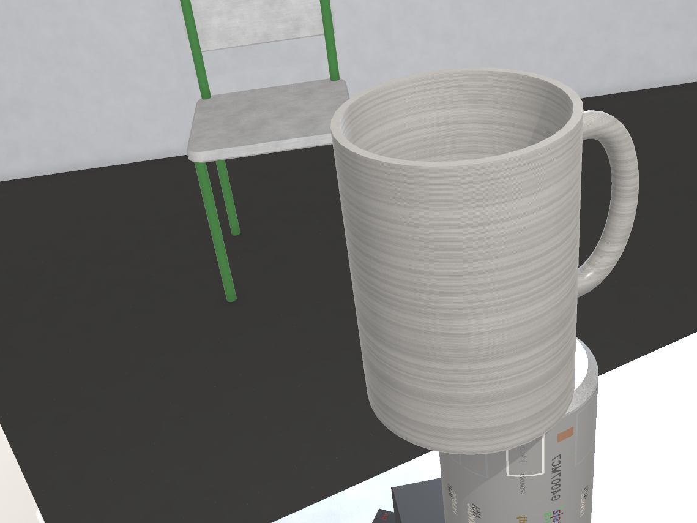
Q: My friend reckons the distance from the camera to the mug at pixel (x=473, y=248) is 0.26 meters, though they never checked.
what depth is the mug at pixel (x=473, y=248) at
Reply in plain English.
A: The range from the camera to the mug at pixel (x=473, y=248) is 0.25 meters.
